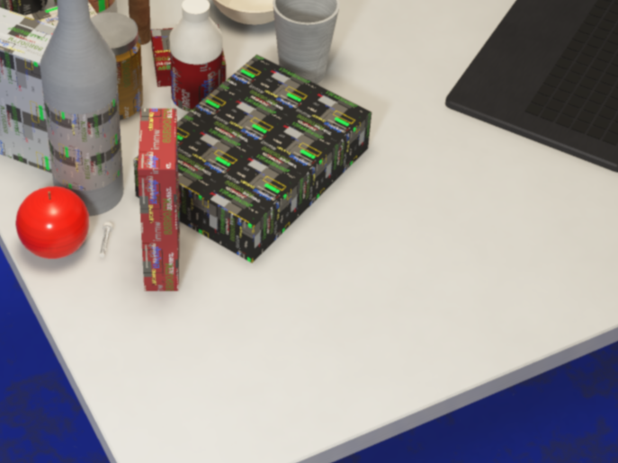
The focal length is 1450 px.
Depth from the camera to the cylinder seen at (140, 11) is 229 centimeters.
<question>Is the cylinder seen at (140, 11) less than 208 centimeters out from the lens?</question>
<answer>no</answer>
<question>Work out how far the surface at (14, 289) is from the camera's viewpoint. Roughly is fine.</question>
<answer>327 centimeters</answer>
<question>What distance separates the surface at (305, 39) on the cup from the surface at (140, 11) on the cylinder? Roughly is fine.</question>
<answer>28 centimeters</answer>
